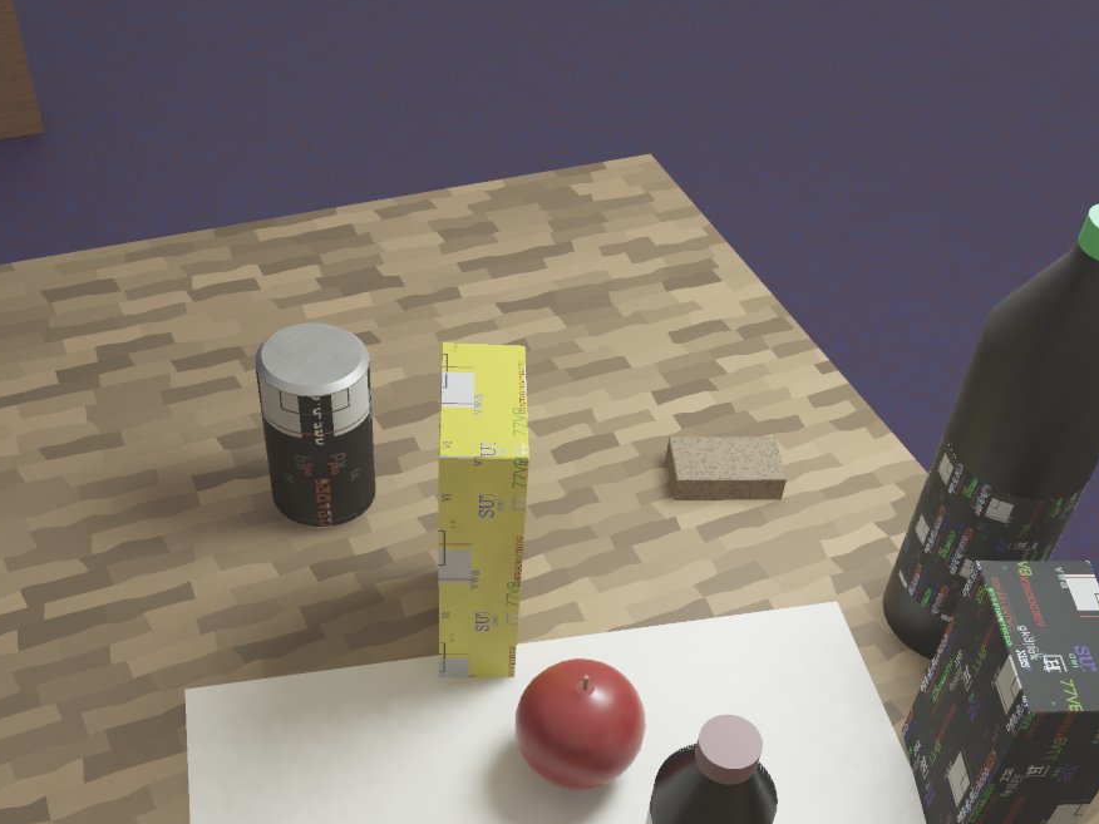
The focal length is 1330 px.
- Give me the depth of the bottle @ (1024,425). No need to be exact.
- That's 71 centimetres.
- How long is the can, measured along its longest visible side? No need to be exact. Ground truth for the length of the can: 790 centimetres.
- 790 centimetres can't be right. It looks like about 13 centimetres.
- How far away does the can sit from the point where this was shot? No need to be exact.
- Roughly 79 centimetres.
